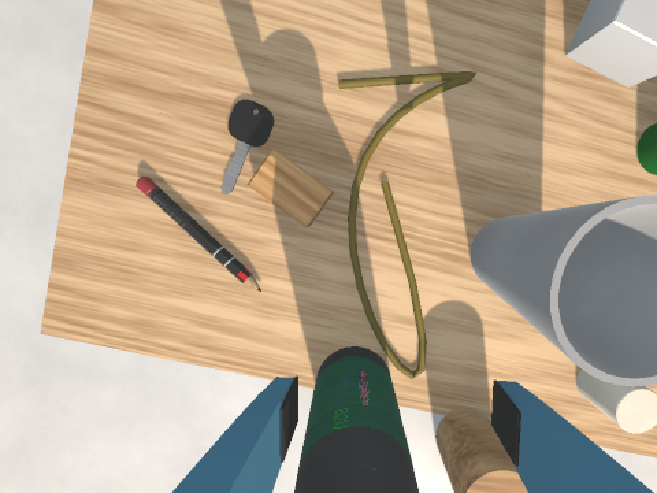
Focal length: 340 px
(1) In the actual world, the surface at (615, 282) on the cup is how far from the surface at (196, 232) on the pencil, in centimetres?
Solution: 22.5cm
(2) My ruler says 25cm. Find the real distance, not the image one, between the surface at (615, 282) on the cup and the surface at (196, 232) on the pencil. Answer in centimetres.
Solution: 25cm
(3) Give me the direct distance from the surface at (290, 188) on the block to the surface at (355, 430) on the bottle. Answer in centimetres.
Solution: 13.8cm
